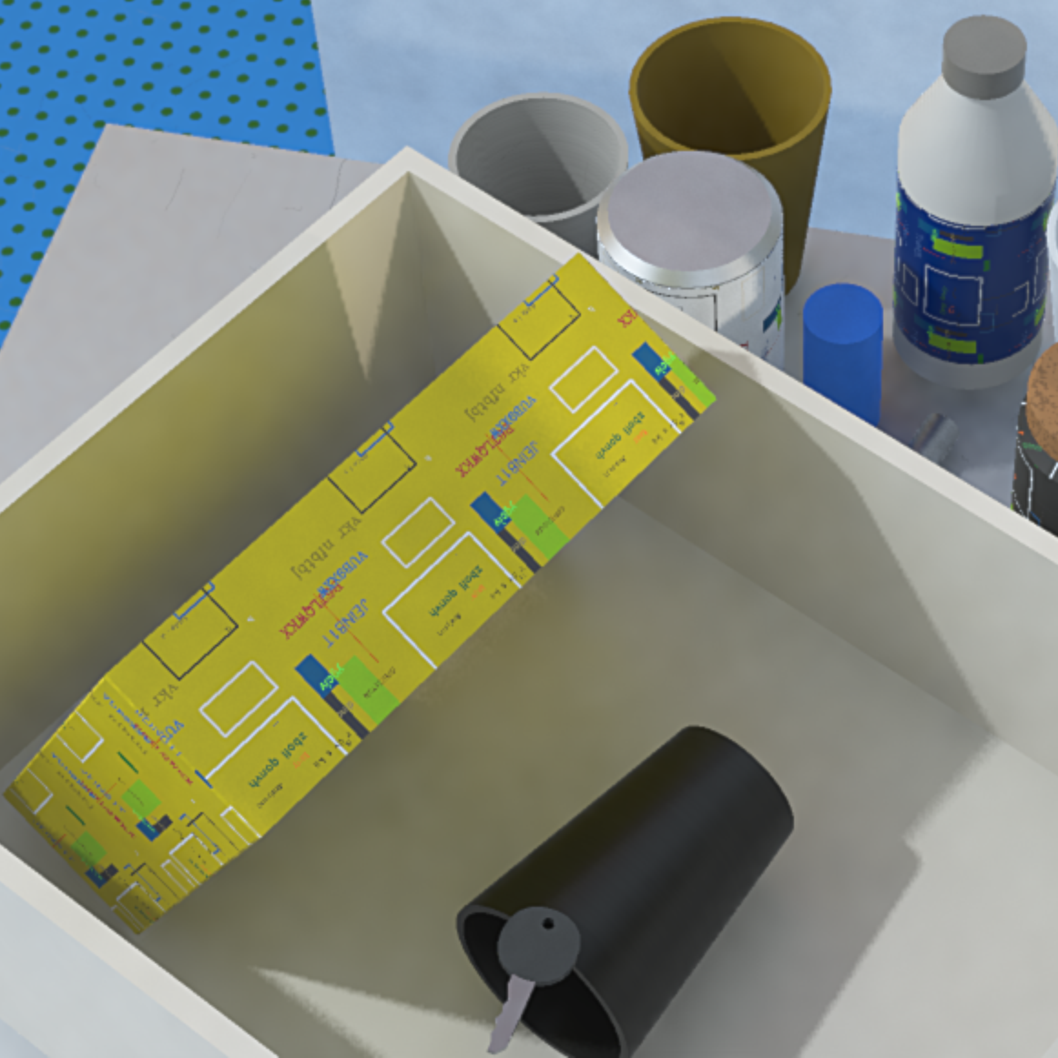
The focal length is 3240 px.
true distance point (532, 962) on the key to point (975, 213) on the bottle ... 330 mm
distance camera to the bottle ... 1177 mm
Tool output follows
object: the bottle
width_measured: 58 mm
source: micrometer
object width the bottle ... 58 mm
